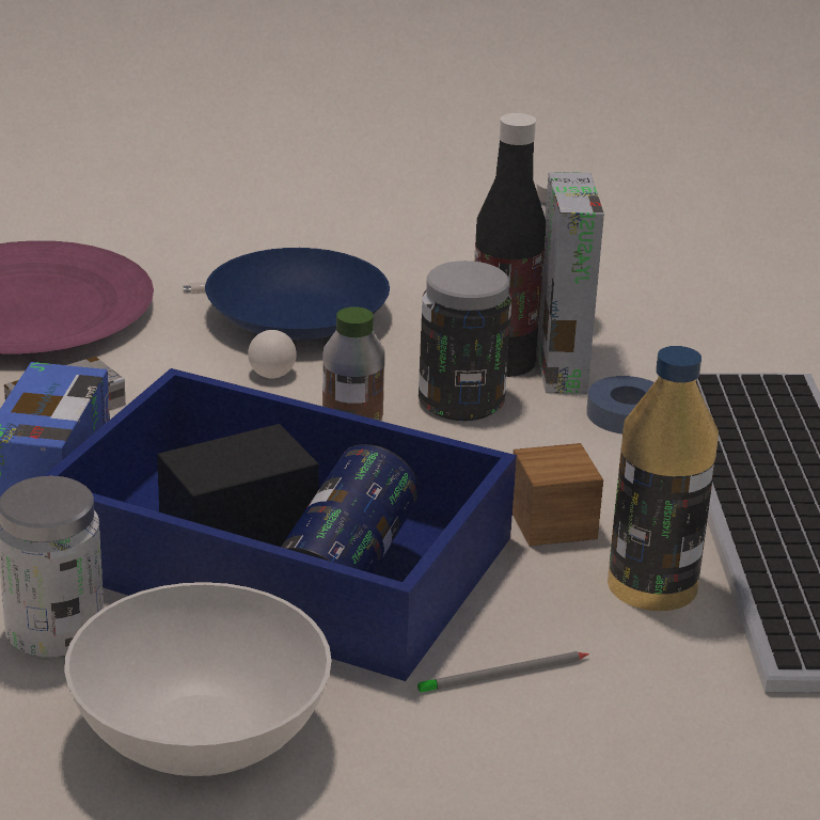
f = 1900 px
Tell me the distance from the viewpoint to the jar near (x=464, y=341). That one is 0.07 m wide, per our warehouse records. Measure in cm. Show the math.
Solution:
True size ~ 7.0 cm (given)
Edge pixels: (421, 338), (509, 342)
Size in the image = sqrt((509 - 421)**2 + (342 - 338)**2) = 88 px
Depth = focal length * true size / size in the image = 1900 * 7.0 / 88 = 151.1 cm
